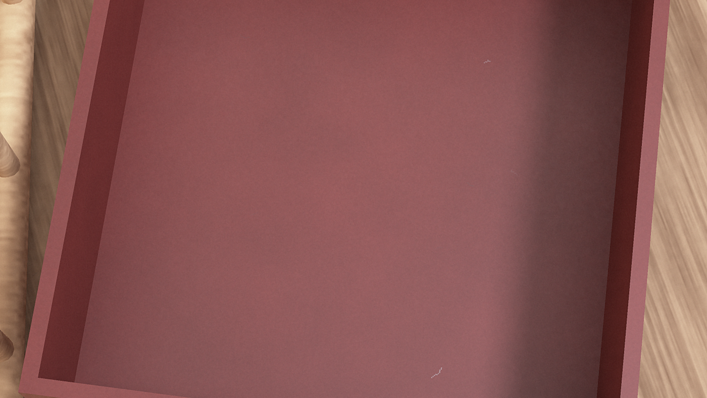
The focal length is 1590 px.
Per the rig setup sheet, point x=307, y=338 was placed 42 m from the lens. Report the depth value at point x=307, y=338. That 42 m doesn't fit this picture. I'd estimate 42 cm.
